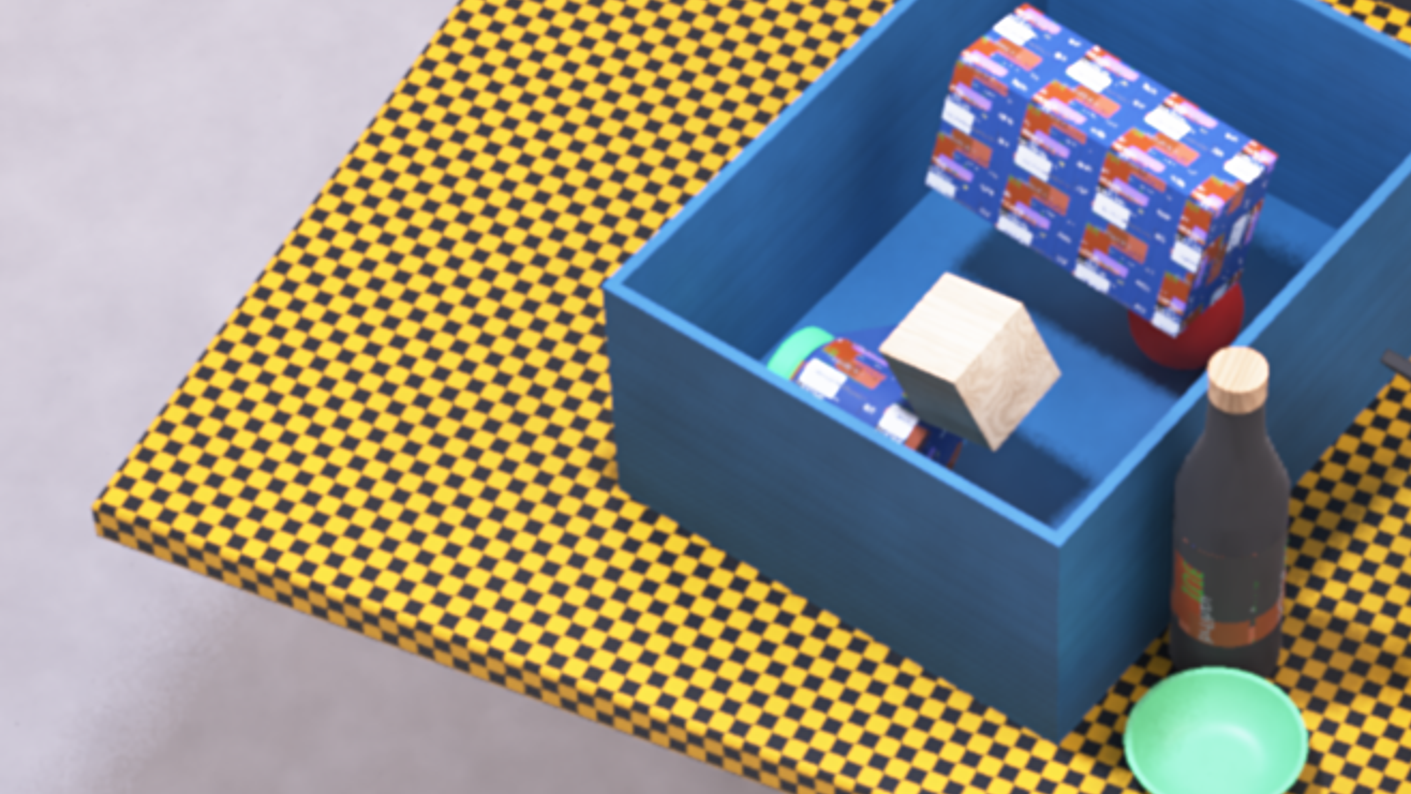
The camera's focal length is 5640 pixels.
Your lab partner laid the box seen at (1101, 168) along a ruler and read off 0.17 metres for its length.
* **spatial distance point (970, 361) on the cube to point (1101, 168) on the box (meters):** 0.13
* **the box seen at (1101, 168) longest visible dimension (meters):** 0.17
